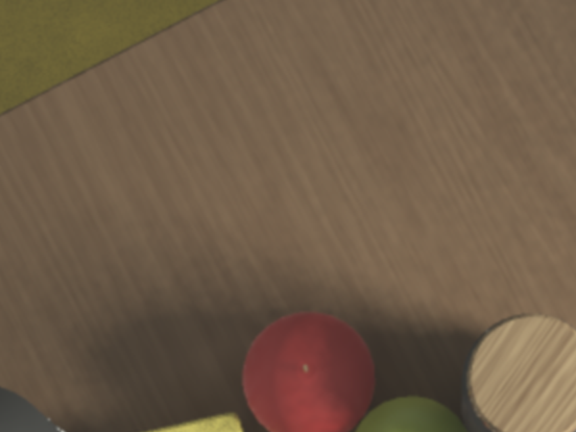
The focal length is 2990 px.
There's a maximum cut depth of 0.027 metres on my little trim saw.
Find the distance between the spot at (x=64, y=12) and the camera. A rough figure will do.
2.4 metres
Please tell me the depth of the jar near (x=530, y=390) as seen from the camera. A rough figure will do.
1.6 metres
